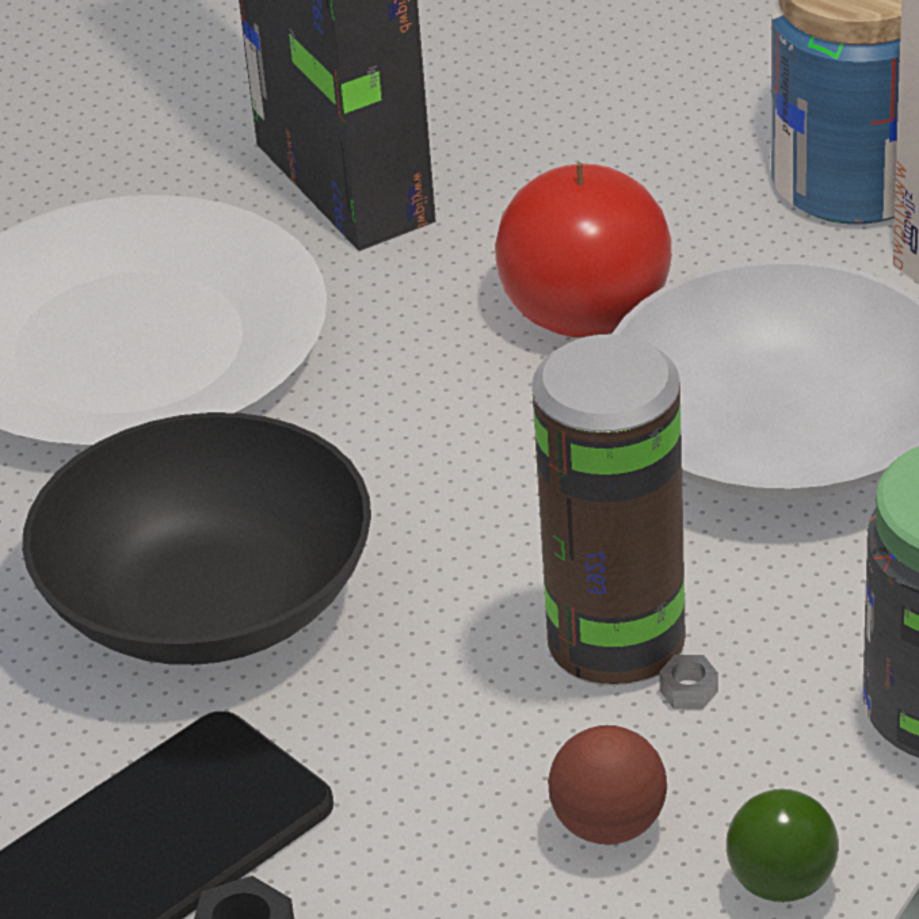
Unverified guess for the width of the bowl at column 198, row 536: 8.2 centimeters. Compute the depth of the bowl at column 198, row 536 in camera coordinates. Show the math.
Physical size ~ 13.2 cm
Endpoints: (23, 538), (366, 538)
Apparent size = 366 - 23 = 343 px
Focal length ~ 3220 px
Depth = focal length * physical size / apparent size = 3220 * 13.2 / 343 = 123.9 cm
